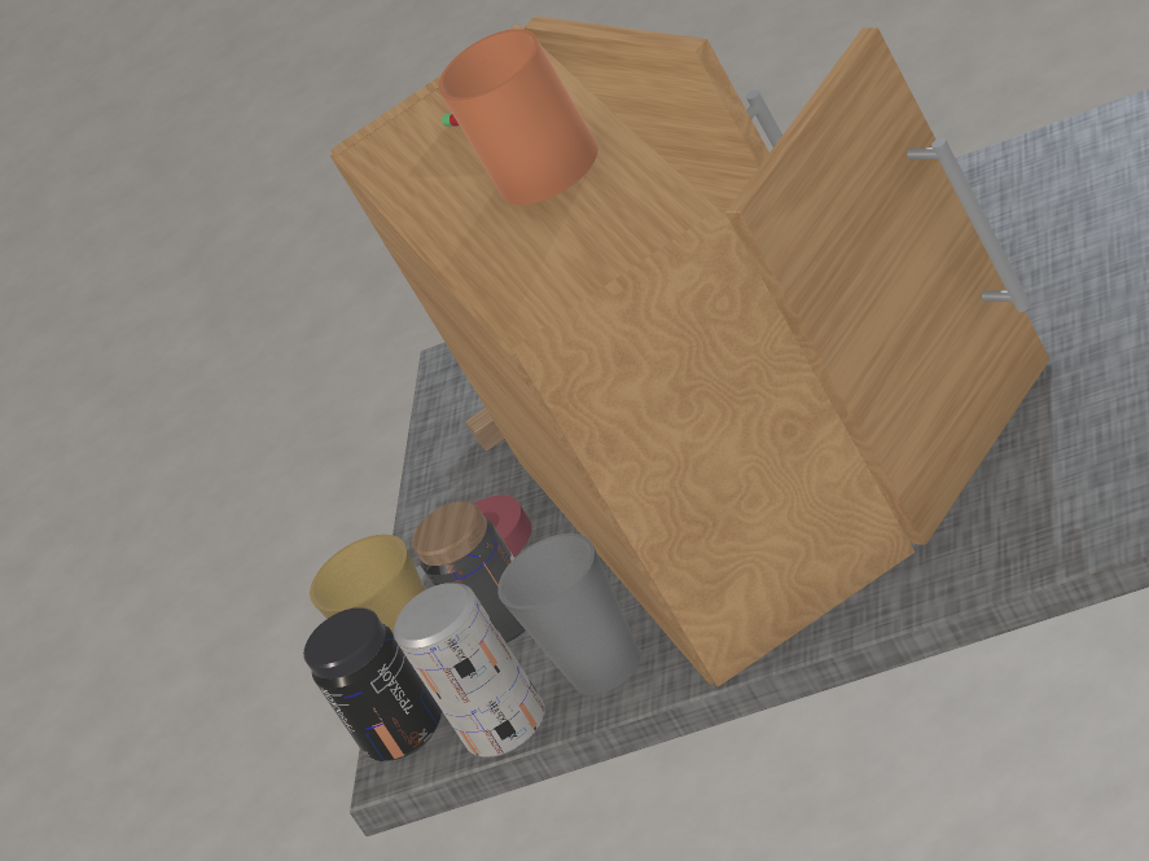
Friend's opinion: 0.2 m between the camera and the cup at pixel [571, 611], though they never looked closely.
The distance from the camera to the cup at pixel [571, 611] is 3.11 m.
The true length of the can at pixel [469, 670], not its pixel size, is 0.13 m.
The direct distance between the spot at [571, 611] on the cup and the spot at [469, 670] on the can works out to 0.08 m.
